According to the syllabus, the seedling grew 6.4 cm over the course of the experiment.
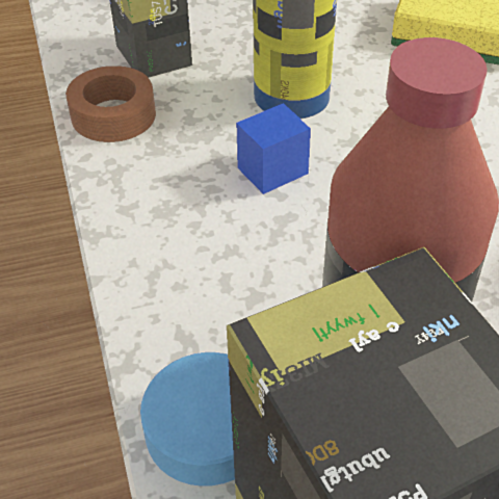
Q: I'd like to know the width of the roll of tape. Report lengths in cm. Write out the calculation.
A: Depth ≈ 48.8 cm
Edge pixels: (69, 111), (153, 97)
Apparent size = √((153 − 69)² + (111 − 97)²) = 85 px
Focal length ≈ 820 px
True size = depth × apparent size ÷ focal length = 48.8 × 85 ÷ 820 = 5.1 cm
